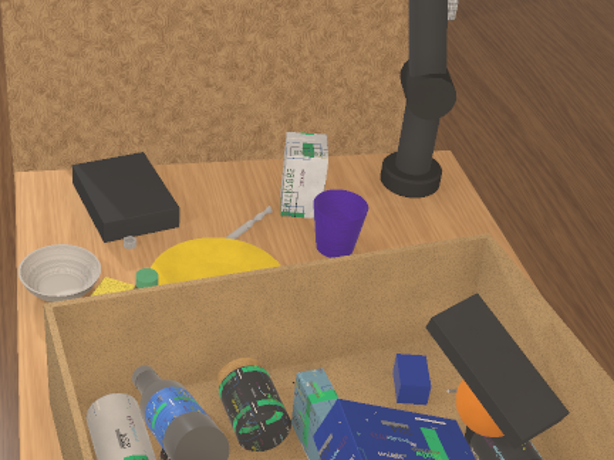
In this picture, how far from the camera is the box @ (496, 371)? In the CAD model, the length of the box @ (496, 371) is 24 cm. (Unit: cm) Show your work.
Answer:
Real span: about 24.0 cm (your figure)
Endpoints: (451, 307), (542, 431)
Span in the image = sqrt((542 - 451)^2 + (431 - 307)^2) = 154 px
Focal length: about 1050 px
Depth = focal length * real span / span in the image = 1050 * 24.0 / 154 = 163.6 cm
